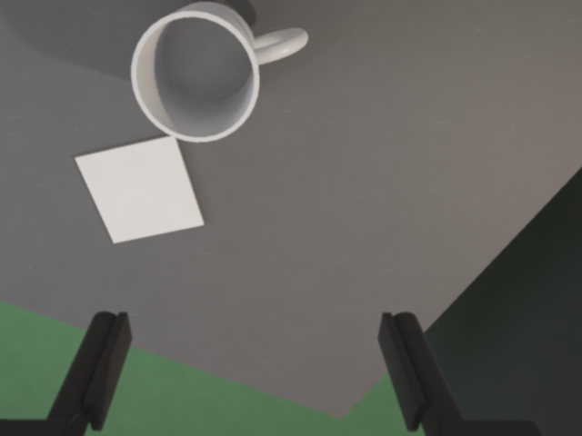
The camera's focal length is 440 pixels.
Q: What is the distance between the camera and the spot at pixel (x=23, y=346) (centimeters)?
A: 143.3 cm
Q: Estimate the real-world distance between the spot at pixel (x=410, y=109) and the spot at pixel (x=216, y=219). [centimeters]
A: 20.3 cm
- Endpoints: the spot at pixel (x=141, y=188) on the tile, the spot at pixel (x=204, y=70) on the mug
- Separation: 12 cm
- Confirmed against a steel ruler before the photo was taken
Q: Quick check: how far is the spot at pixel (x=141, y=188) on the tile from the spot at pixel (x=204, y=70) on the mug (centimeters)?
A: 12 cm
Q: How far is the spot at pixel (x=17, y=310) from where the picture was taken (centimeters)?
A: 131.4 cm
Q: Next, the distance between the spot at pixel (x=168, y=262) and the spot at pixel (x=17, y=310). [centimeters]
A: 117.9 cm
